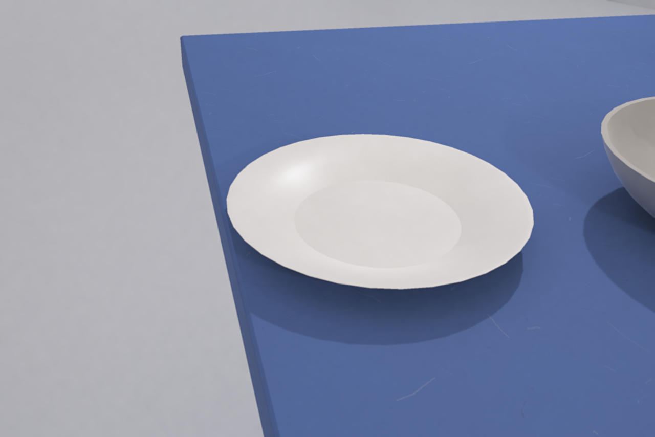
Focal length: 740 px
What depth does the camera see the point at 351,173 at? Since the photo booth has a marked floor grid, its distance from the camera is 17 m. Roughly 16.7 in. The 17 m figure must have the wrong number or unit.
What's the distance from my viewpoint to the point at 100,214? The depth is 62.7 in.
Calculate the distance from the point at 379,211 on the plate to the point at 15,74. Looks like 85.5 in.
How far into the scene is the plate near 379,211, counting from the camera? I'd estimate 15.5 in.
